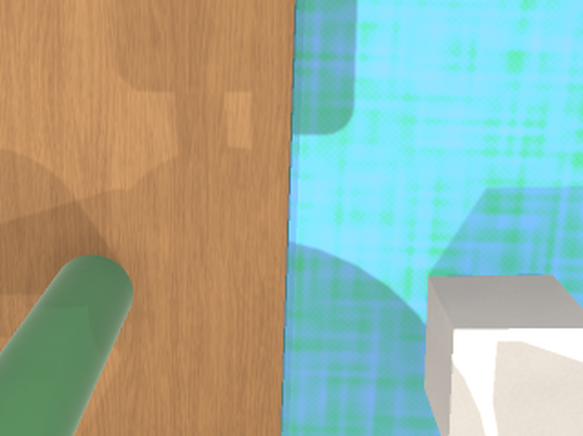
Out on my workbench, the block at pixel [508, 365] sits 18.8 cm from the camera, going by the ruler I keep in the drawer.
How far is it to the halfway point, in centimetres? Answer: 9.4
